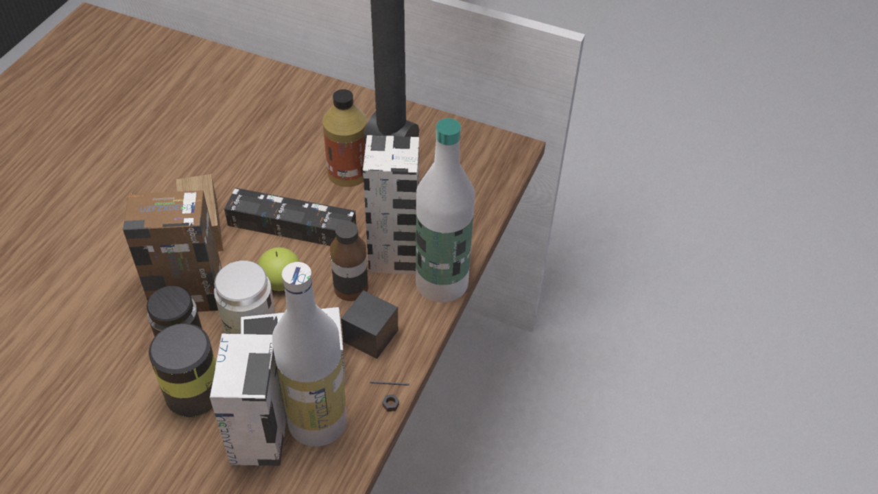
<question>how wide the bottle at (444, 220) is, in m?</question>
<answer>About 0.07 metres.</answer>
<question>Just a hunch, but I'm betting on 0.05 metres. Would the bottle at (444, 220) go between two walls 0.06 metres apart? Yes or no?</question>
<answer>No.</answer>
